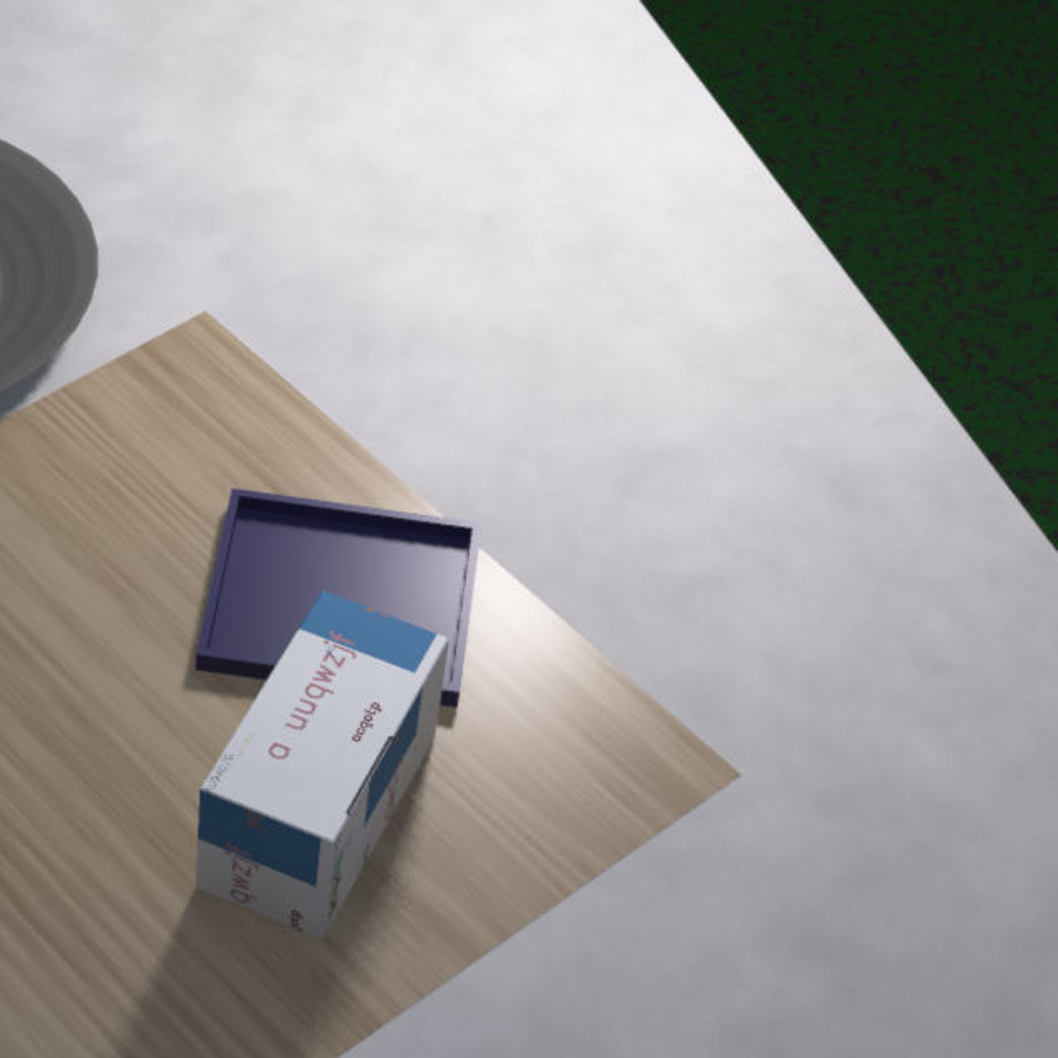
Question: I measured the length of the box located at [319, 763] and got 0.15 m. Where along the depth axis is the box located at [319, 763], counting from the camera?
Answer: 1.22 m

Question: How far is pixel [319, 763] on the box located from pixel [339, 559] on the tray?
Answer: 0.2 m

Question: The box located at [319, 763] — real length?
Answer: 0.15 m

